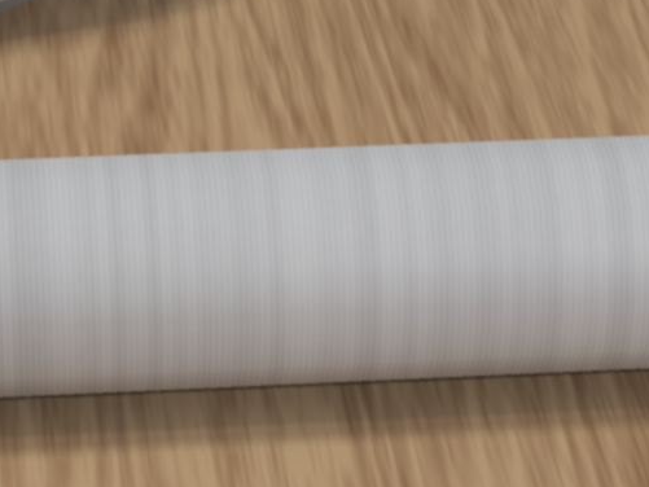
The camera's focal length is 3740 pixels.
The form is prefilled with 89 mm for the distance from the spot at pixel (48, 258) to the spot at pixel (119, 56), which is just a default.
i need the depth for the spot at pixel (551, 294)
383 mm

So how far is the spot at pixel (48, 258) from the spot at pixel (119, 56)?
94 mm

